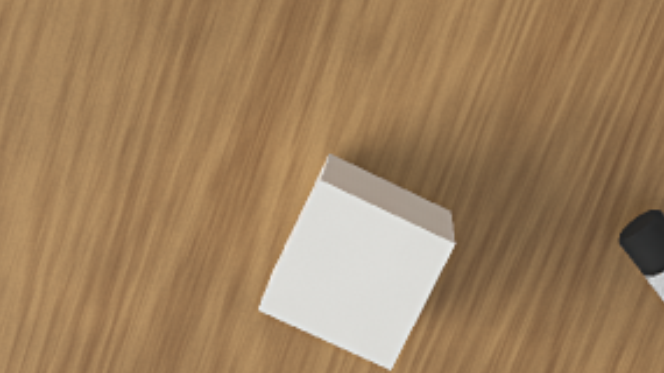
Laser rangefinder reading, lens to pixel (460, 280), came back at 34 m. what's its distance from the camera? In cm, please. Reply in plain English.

It looks closer to 33.9 centimetres, so I'd double-check that 34 m.

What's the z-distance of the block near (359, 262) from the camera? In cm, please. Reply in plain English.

The depth is 30.5 centimetres.

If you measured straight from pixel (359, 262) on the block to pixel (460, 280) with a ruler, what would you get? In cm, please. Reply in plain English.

The distance is about 4.4 centimetres.

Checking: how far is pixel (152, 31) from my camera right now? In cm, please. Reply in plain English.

Somewhere near 33.1 centimetres.

